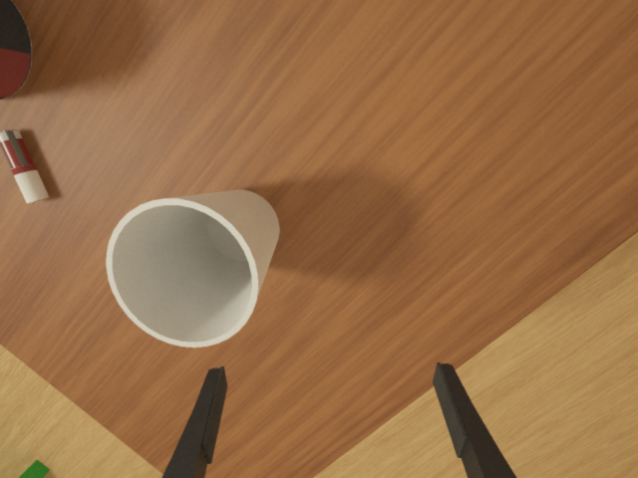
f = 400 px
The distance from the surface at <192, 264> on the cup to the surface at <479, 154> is 19.5 centimetres.
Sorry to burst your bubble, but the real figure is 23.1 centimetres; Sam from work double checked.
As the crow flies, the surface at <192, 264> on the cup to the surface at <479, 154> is 23.1 centimetres.
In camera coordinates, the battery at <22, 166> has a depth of 32.8 centimetres.
